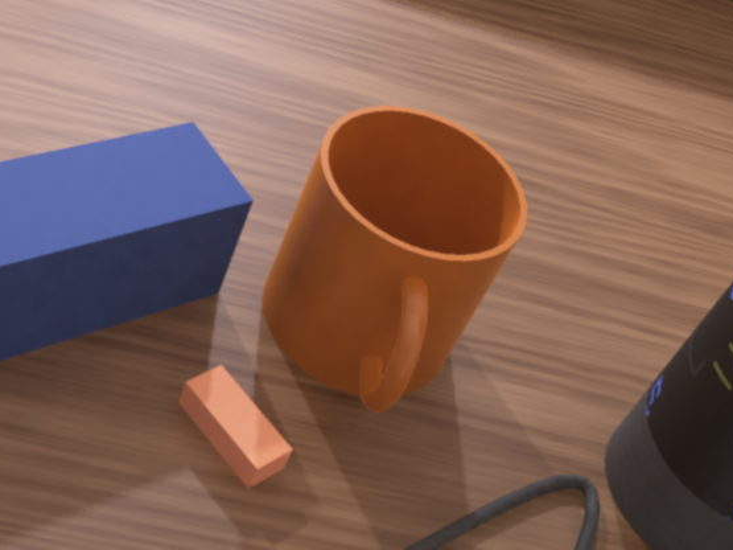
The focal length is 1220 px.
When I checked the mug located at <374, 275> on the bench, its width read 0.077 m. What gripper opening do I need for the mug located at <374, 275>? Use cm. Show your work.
Actual span ≈ 7.7 cm, as given
There's nothing to calculate: the width is 7.7 cm.
